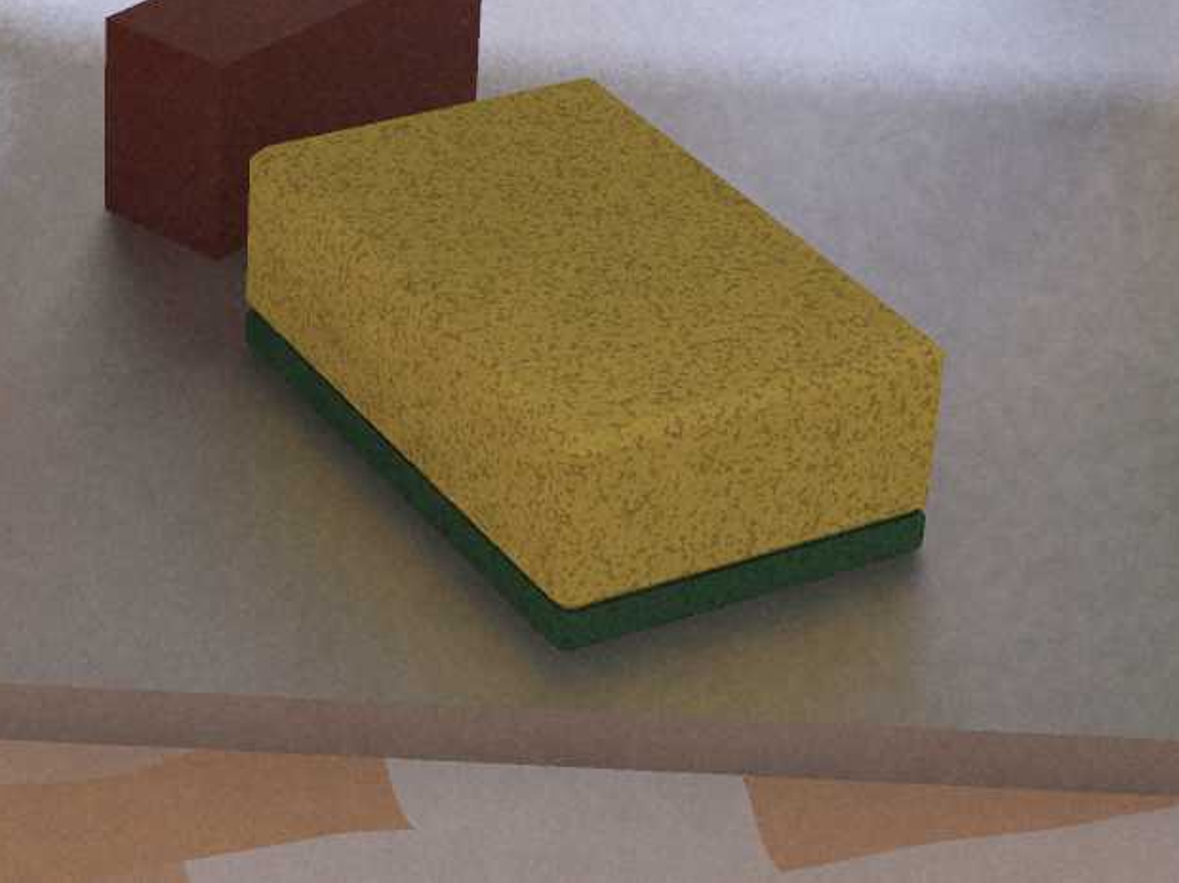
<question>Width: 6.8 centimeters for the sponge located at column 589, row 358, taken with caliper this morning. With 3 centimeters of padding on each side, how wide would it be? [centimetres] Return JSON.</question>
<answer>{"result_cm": 12.8}</answer>
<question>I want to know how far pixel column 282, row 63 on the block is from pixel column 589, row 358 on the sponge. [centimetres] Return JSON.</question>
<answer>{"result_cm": 10.5}</answer>
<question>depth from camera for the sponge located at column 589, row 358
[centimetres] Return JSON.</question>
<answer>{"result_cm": 53.2}</answer>
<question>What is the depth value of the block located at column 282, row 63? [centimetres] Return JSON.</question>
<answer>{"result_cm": 61.8}</answer>
